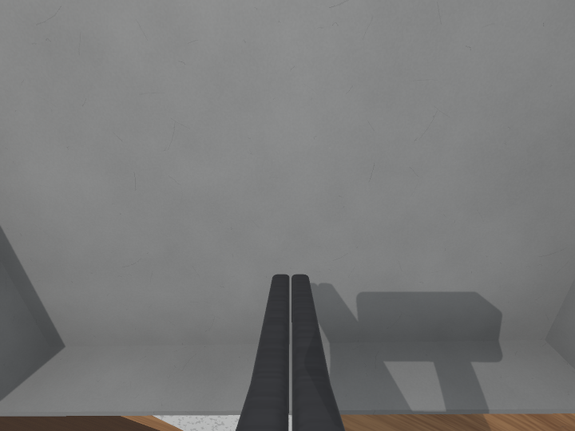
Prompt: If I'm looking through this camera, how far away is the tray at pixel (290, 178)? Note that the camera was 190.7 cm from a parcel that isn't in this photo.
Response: 11.1 cm

